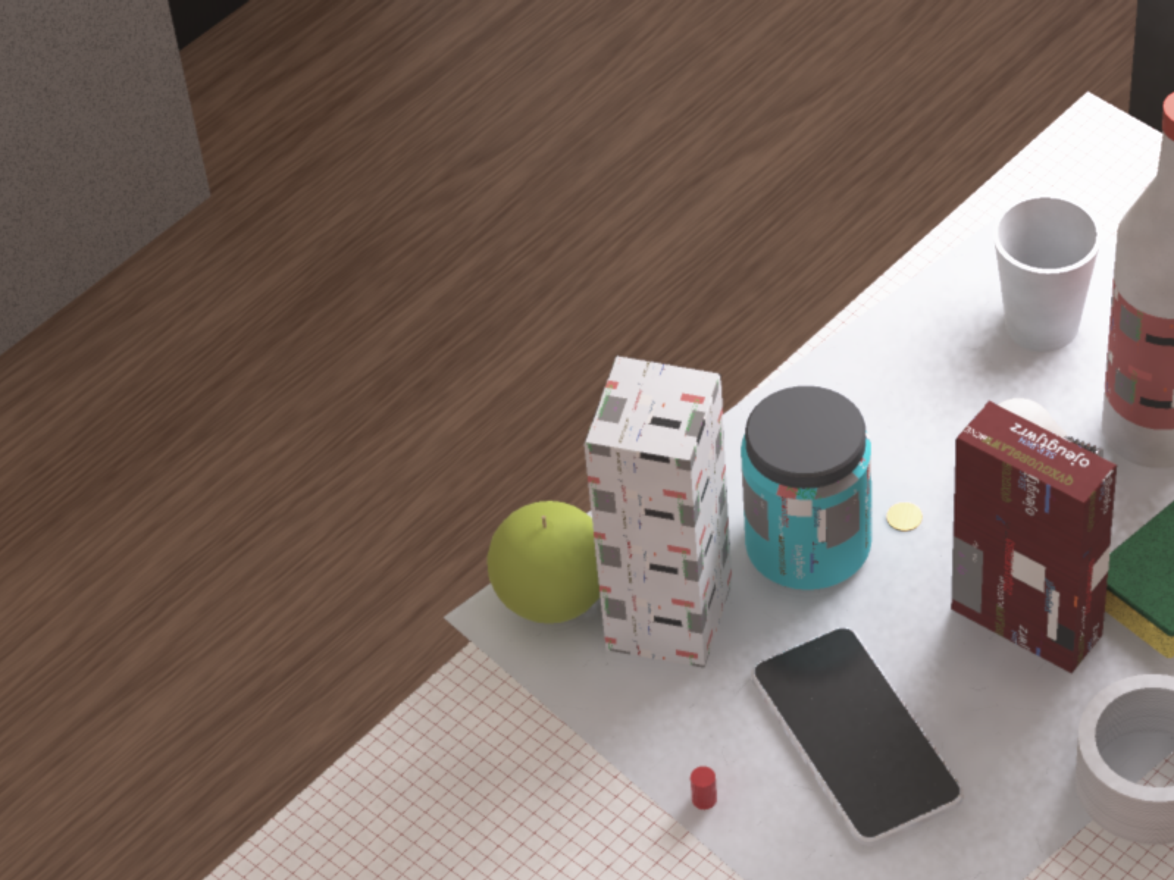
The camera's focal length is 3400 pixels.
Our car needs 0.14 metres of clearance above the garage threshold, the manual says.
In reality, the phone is 0.07 metres wide.
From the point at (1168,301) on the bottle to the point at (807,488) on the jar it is 0.26 metres.
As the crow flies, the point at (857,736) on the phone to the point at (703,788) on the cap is 0.11 metres.
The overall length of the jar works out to 0.13 metres.
